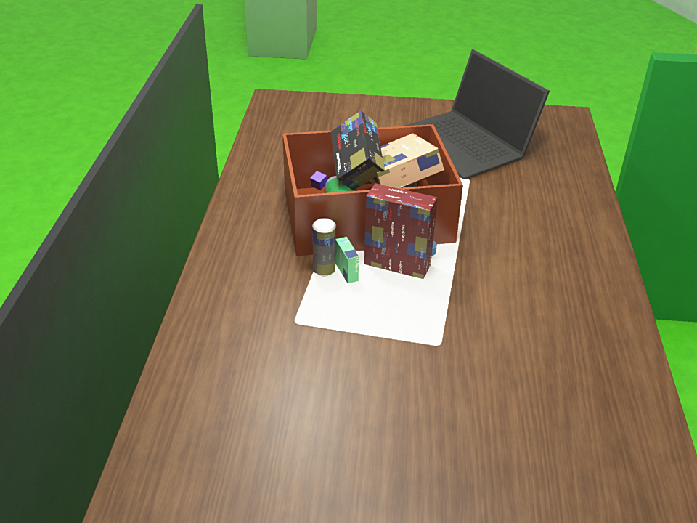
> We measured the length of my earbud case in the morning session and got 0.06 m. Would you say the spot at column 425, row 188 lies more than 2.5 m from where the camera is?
No.
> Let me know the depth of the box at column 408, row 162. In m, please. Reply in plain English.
The box at column 408, row 162 has a depth from the camera of 1.97 m.
